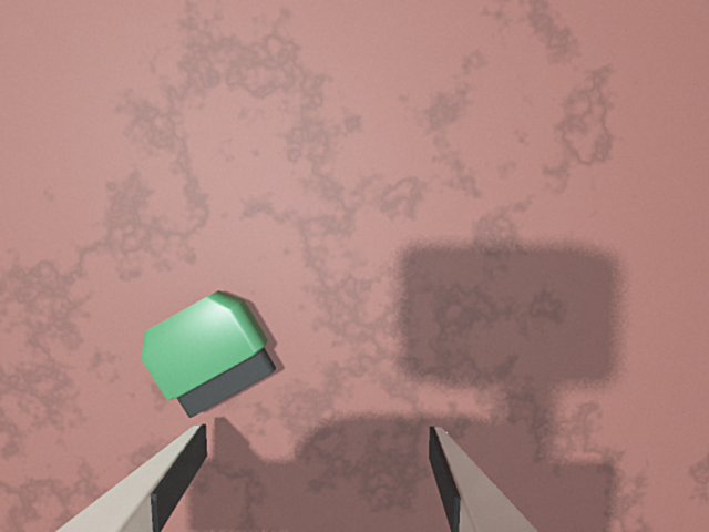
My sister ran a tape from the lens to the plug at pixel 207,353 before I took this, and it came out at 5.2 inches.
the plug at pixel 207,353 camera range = 5.2 inches.
